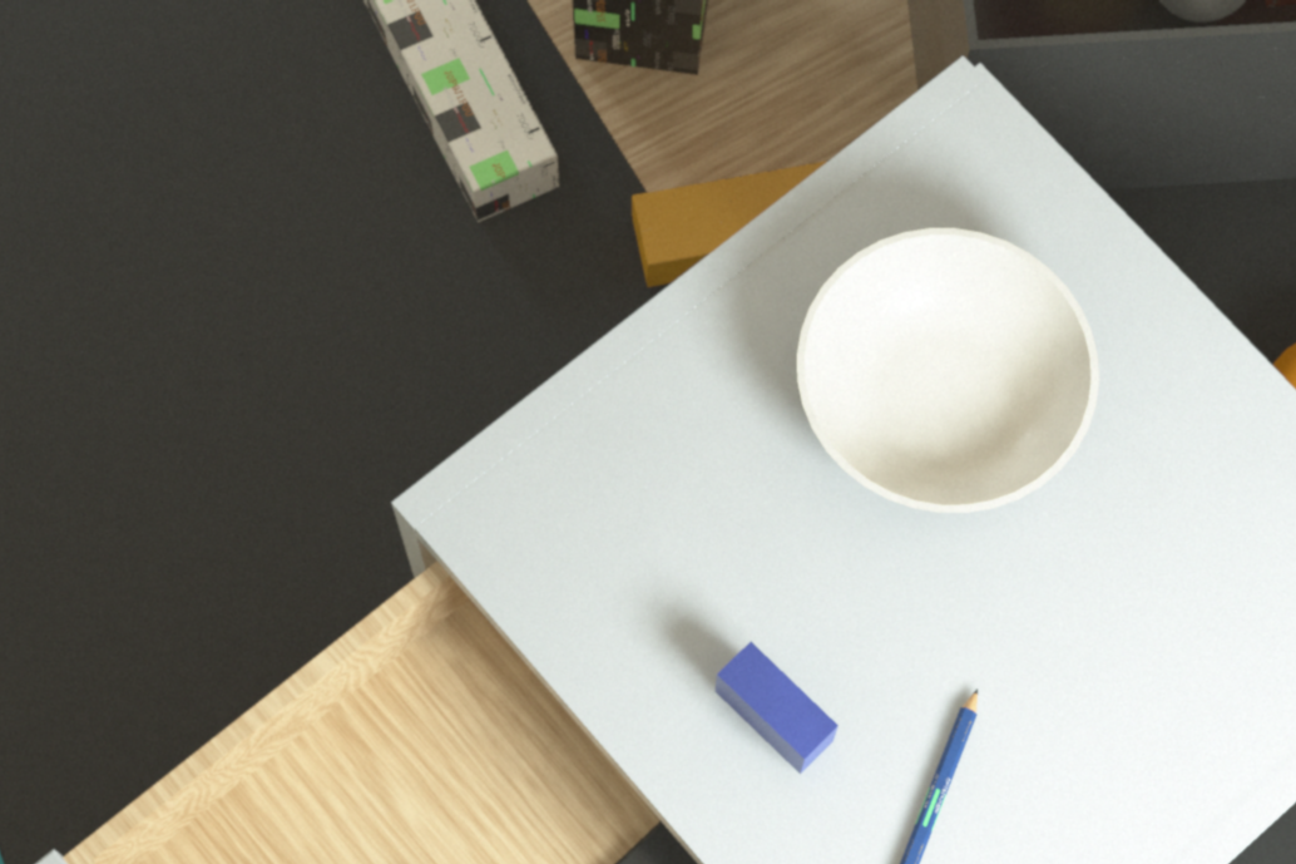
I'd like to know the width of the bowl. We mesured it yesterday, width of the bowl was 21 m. 21 m can't be right. It looks like about 0.119 m.
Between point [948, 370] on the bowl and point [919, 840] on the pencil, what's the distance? approximately 0.194 m
